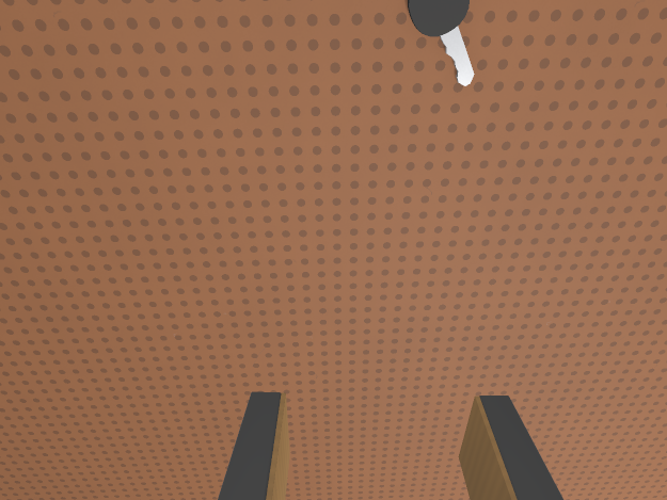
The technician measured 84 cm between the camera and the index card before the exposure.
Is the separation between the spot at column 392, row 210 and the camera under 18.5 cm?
No
